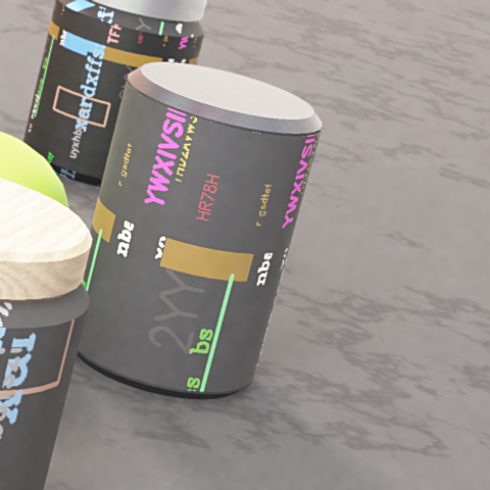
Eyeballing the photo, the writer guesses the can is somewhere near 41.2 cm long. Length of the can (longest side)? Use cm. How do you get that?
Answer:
Depth ≈ 78.8 cm
Endpoints: (152, 392), (231, 73)
Size in pixels = √((231 - 152)² + (392 - 73)²) = 329 px
Focal length ≈ 2120 px
True size = depth × size in pixels / focal length = 78.8 × 329 / 2120 = 12.2 cm
